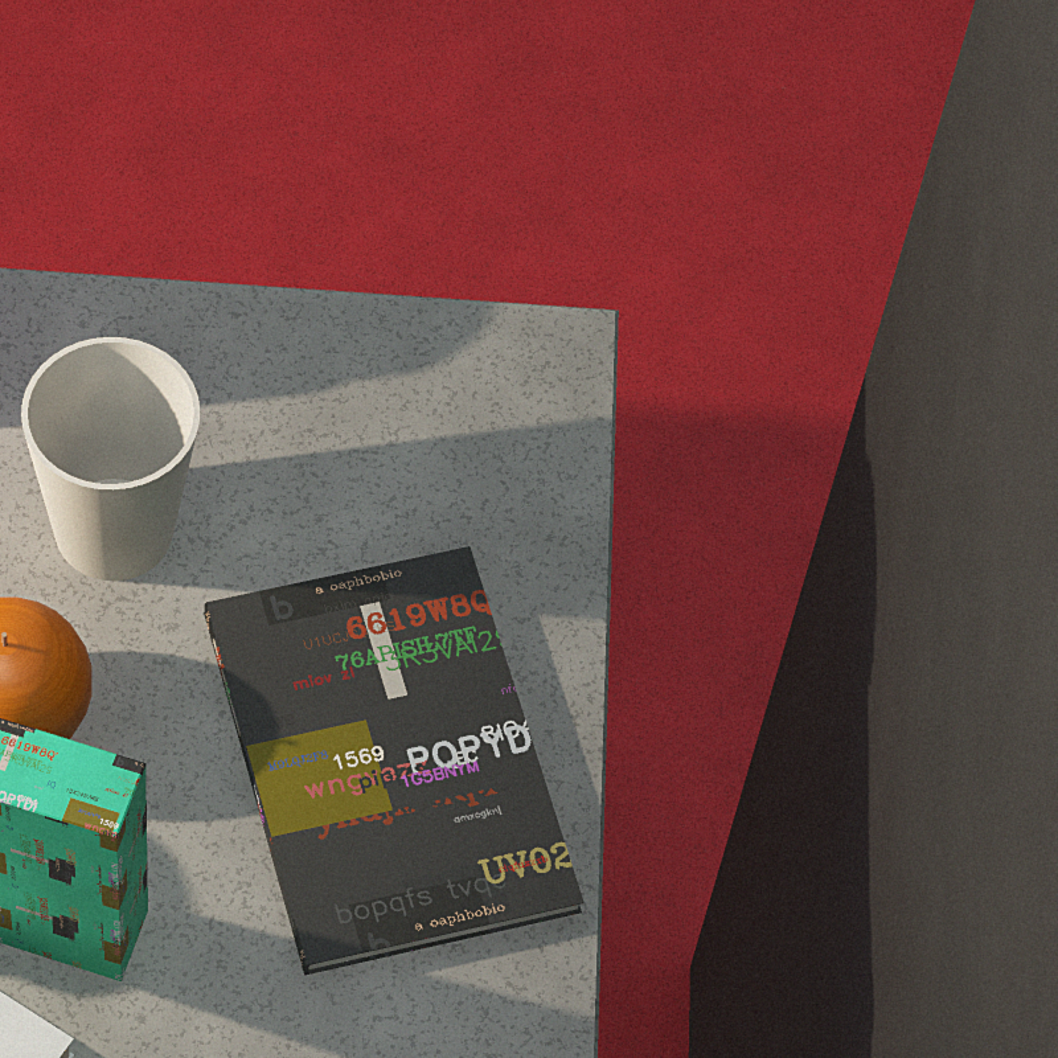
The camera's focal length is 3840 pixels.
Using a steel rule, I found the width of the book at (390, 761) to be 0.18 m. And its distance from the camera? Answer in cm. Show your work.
Physical size ~ 18.0 cm (given)
Edge pixels: (255, 796), (526, 720)
Size in pixels = sqrt((526 - 255)**2 + (796 - 720)**2) = 281 px
Distance = focal length * physical size / size in pixels = 3840 * 18.0 / 281 = 246.0 cm
